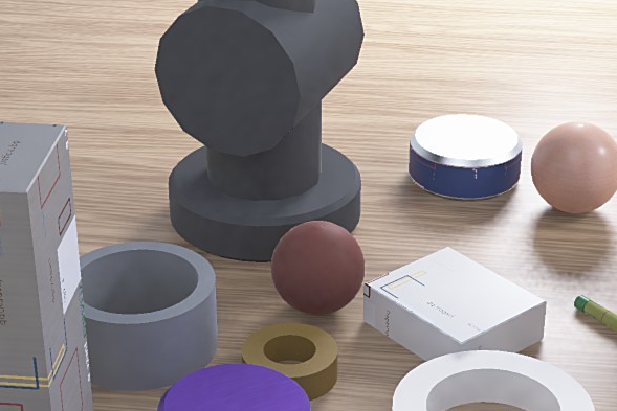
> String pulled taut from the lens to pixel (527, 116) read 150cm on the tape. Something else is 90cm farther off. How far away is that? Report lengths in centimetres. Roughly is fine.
240cm
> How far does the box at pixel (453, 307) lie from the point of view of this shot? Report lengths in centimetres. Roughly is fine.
111cm
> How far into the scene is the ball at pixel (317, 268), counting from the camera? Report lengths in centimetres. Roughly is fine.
113cm
